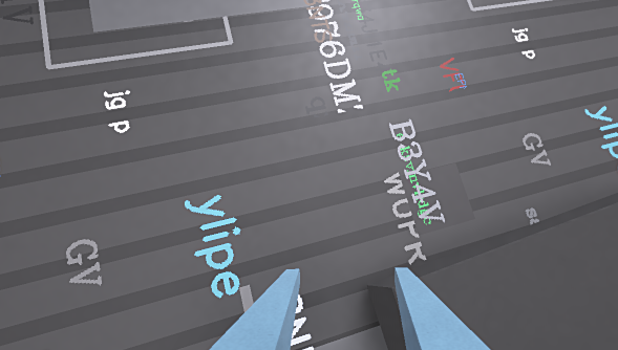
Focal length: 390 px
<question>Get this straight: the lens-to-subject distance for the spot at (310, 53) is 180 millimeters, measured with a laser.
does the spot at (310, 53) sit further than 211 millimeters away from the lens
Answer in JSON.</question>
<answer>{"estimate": false}</answer>
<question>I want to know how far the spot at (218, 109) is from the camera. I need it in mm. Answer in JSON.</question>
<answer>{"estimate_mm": 169}</answer>
